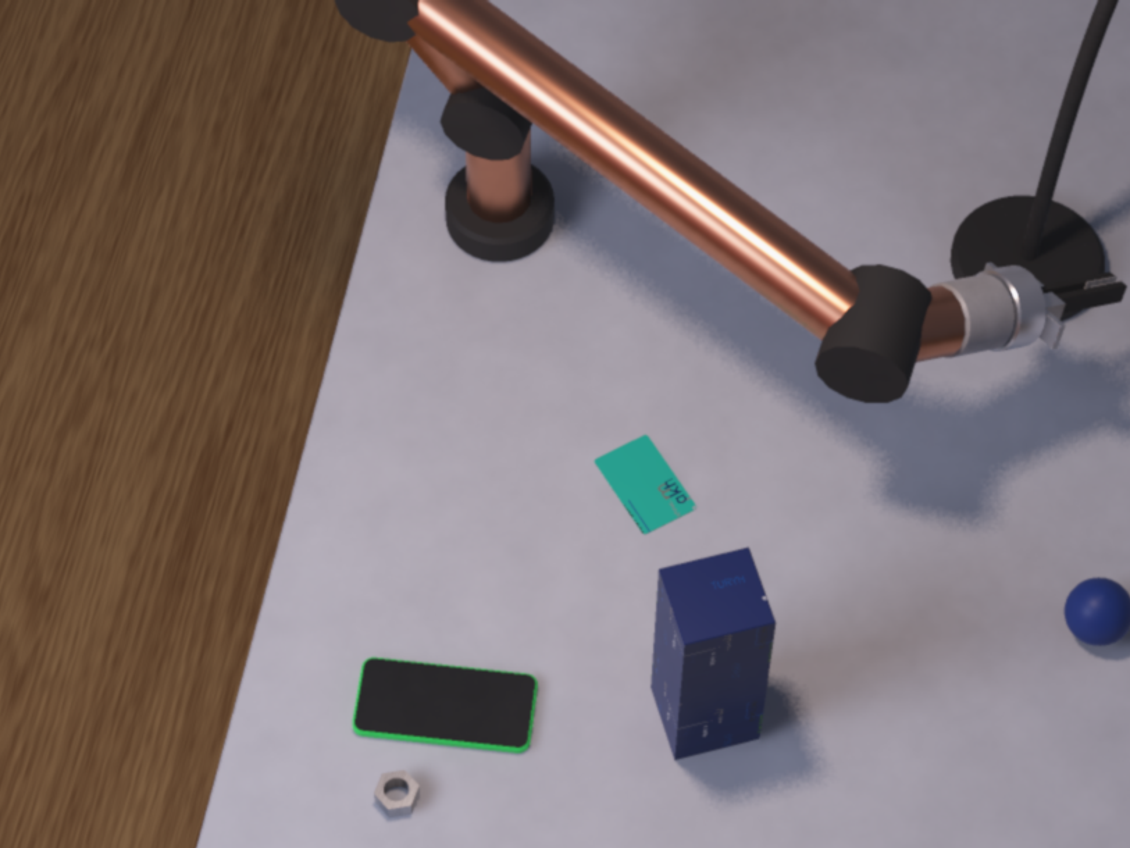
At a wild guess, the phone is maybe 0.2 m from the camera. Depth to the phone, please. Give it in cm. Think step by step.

Actual span: about 14.6 cm
Edge pixels: (356, 695), (533, 714)
Span in pixels = sqrt((533 - 356)^2 + (714 - 695)^2) = 178 px
Focal length: about 2930 px
Distance = focal length * actual span / span in pixels = 2930 * 14.6 / 178 = 240.3 cm
